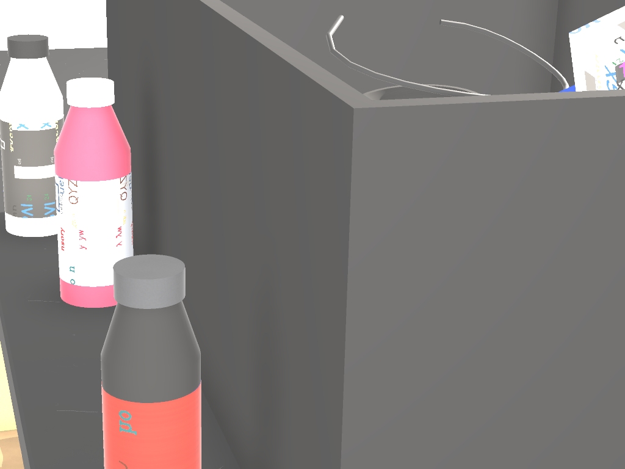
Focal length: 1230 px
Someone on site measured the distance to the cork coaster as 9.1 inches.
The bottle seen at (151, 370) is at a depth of 20.1 inches.
